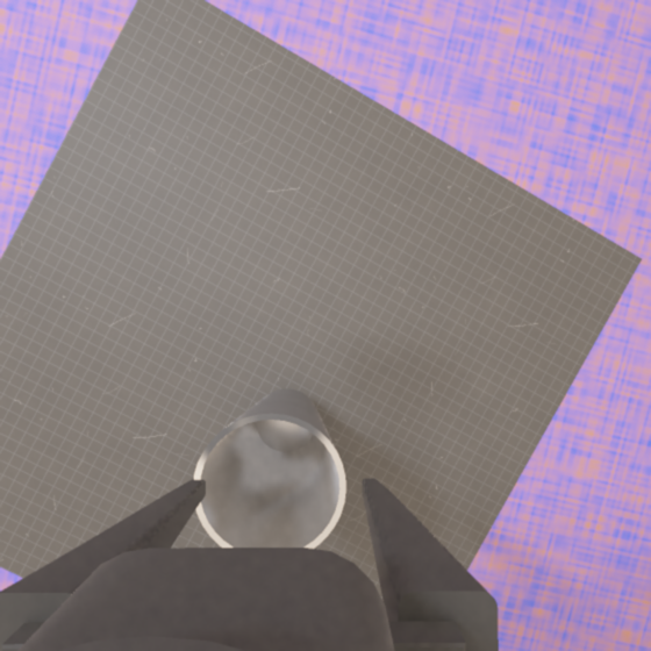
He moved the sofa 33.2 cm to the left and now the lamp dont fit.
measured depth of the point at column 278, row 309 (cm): 25.3
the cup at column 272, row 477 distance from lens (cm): 22.1
